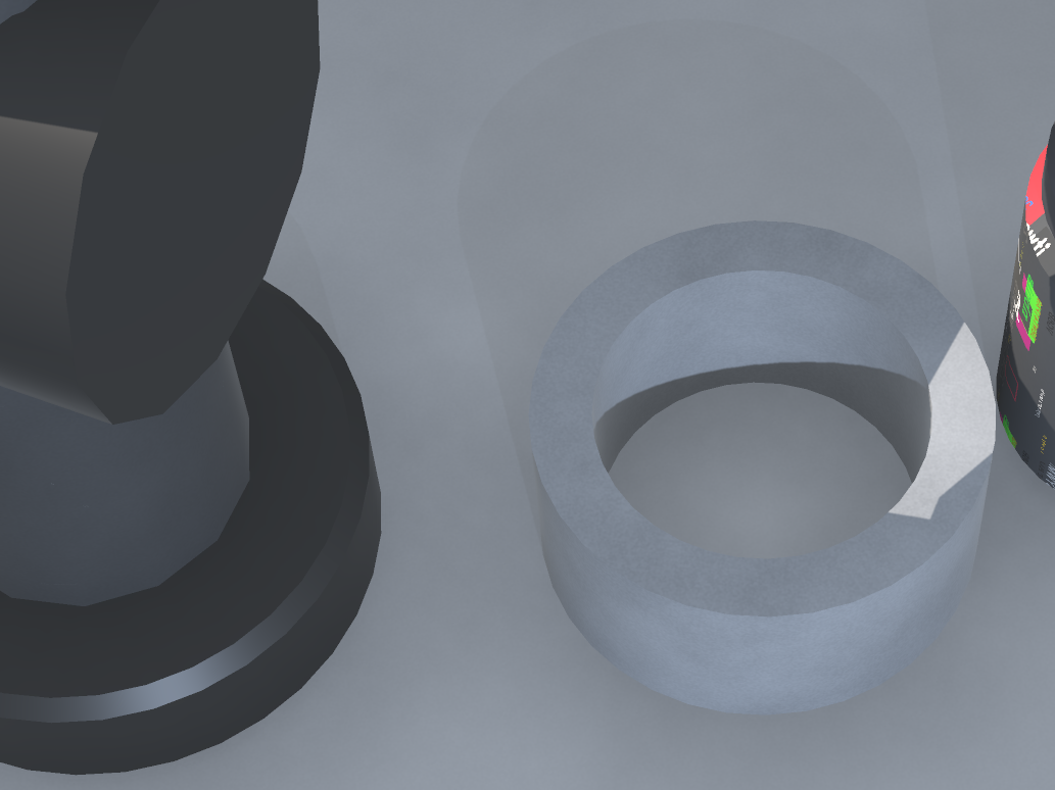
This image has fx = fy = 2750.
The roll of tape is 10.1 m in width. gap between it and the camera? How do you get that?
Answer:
10.1 m can't be right, so I'll go by the picture.
Physical span ≈ 10.1 cm
Opposite edges: (536, 488), (994, 446)
Apparent span = sqrt((994 - 536)^2 + (488 - 446)^2) = 460 px
Depth = focal length * physical span / apparent span = 2750 * 10.1 / 460 = 60.4 cm
